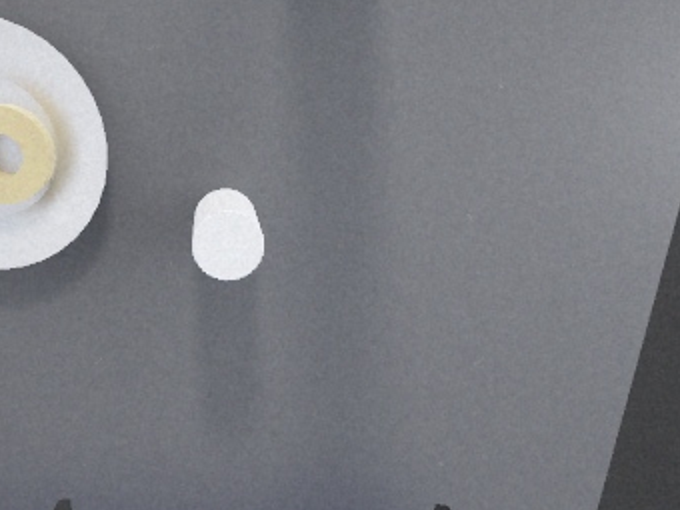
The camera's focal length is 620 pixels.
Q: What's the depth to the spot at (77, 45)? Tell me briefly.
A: About 43.5 cm.
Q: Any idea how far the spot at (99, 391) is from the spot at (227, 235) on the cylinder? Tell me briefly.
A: roughly 21.3 cm
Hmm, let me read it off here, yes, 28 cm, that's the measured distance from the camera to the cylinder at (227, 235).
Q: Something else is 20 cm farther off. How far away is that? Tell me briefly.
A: That would be 48 cm.
